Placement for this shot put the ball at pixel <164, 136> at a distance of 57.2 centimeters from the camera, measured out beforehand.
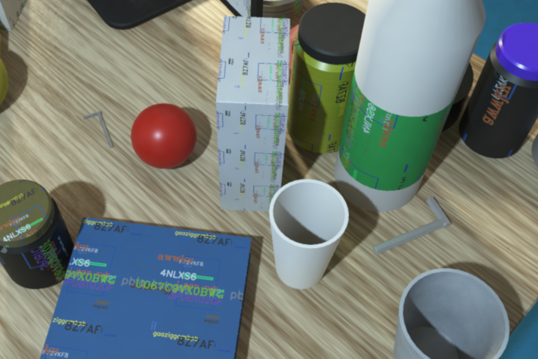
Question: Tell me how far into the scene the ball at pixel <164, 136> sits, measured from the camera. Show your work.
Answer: Depth ≈ 57.2 cm (from the question)
So the depth is 57.2 cm.
